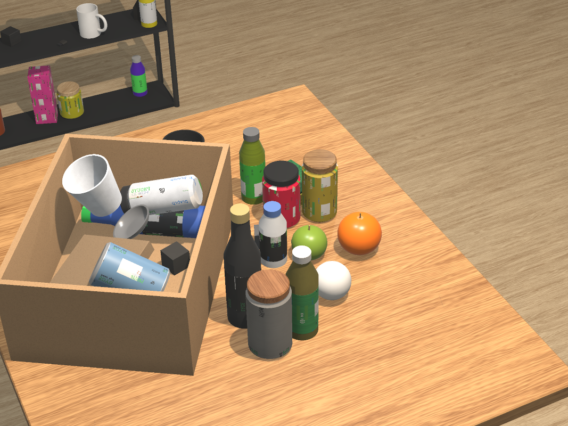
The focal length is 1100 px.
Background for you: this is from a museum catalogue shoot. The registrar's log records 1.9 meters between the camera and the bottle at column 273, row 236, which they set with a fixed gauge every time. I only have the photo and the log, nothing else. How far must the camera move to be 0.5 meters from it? 1.4 meters
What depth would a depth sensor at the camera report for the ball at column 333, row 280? about 1.84 meters
